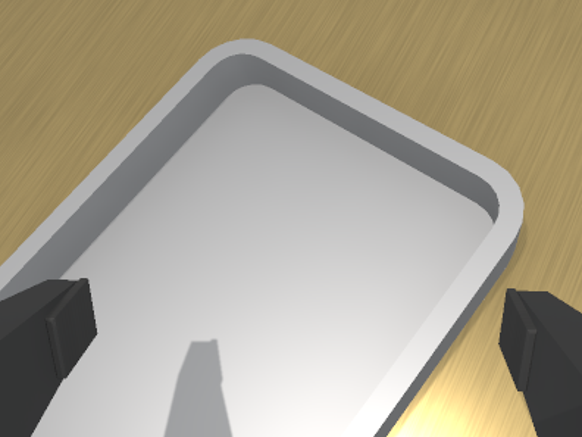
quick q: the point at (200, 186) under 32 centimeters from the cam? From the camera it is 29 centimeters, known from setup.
Yes
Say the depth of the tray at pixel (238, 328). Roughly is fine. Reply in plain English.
The camera is 25 centimeters from the tray at pixel (238, 328).
